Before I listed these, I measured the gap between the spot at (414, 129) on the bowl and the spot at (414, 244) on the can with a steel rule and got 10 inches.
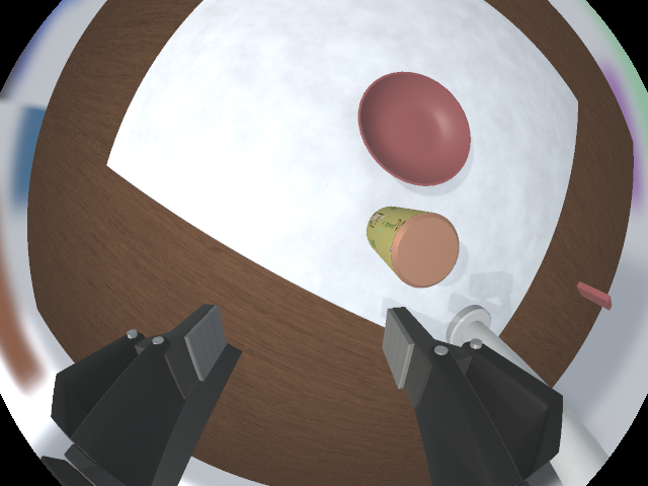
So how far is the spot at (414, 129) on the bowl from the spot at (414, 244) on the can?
10 inches.
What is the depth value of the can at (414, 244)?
9 inches.
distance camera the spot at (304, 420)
82 inches.
